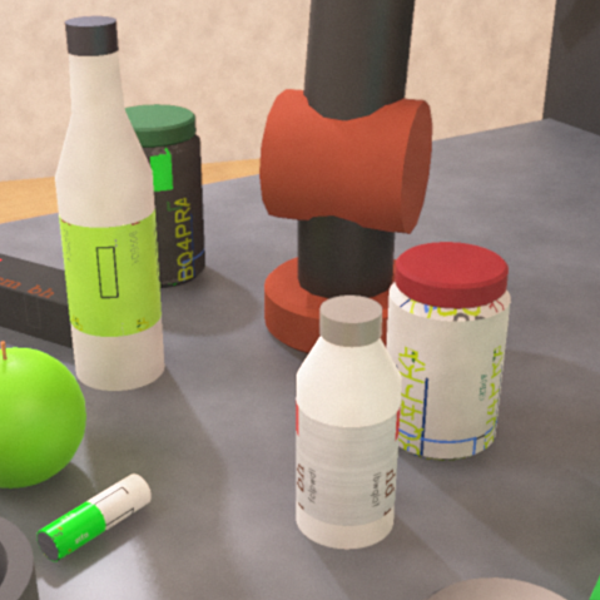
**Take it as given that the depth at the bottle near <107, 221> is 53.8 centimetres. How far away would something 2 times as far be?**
107.6 centimetres.

